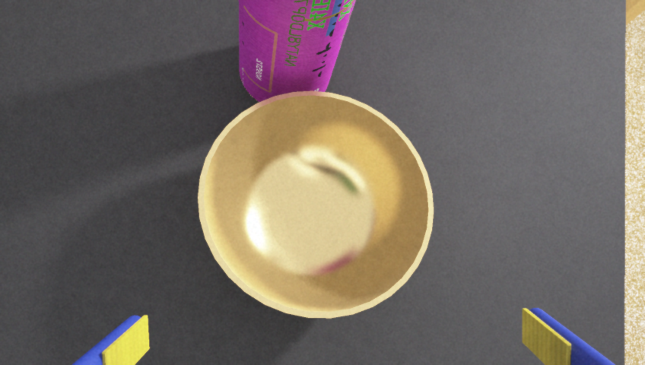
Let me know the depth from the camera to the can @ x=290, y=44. About 9.7 inches from the camera.
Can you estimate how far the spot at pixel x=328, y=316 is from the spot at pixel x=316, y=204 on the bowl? Approximately 3.6 inches.
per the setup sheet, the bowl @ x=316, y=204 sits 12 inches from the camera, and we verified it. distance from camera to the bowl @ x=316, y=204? The camera is 12 inches from the bowl @ x=316, y=204.
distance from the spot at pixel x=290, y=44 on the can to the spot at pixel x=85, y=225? Straight line: 6.7 inches.
